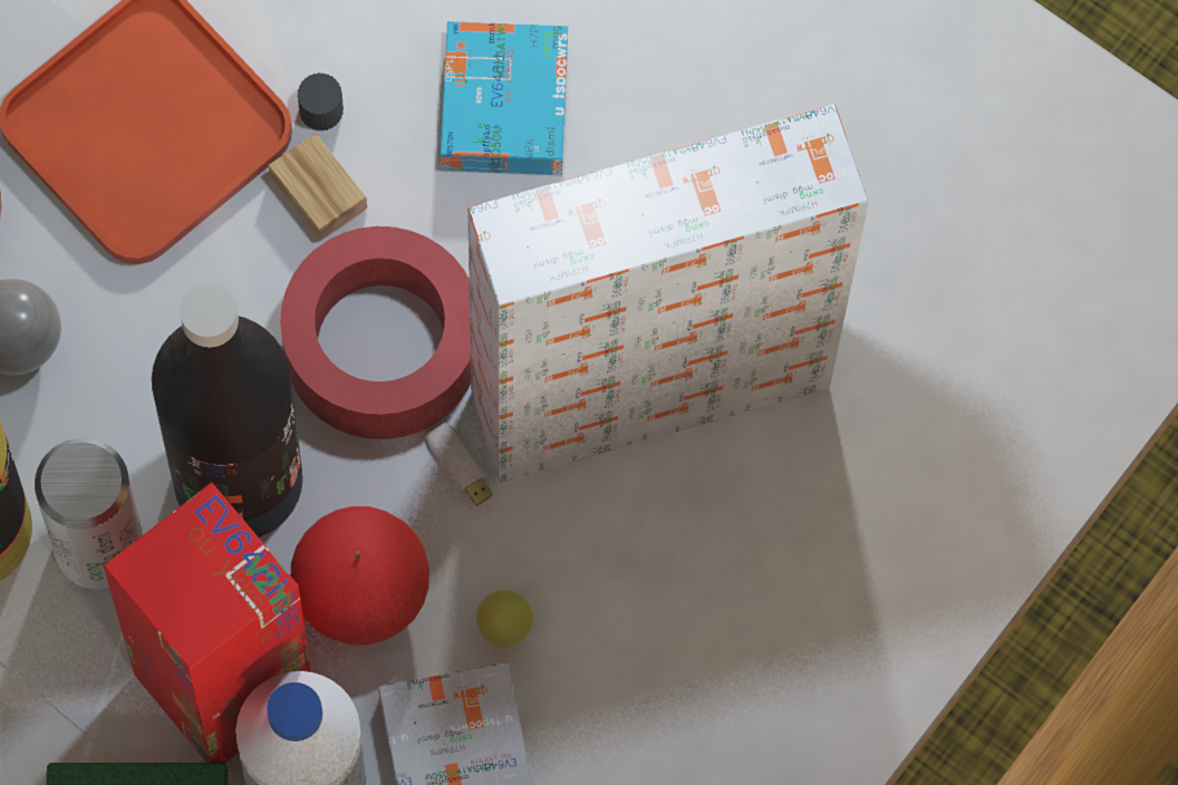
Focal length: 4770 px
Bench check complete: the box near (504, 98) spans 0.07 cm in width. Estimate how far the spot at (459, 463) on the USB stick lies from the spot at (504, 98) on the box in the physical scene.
About 0.22 m.
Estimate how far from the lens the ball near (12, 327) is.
Approximately 2.77 m.
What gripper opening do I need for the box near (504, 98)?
I think there's been a mix-up: it looks like 0.07 m, not 0.07 cm.
